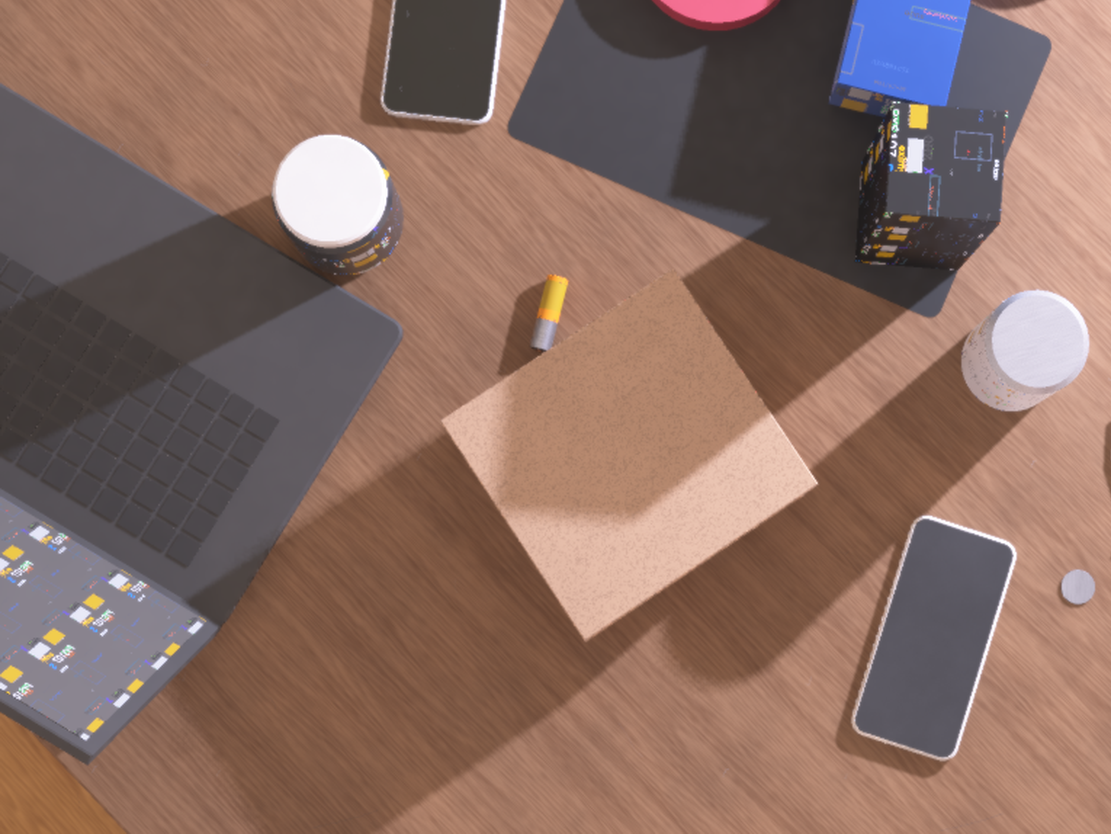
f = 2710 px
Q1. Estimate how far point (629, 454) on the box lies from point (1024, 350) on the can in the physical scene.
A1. 0.26 m

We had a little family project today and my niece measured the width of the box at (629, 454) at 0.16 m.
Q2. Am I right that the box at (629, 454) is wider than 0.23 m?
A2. no

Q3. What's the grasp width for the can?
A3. 0.06 m

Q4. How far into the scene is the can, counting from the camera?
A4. 1.55 m

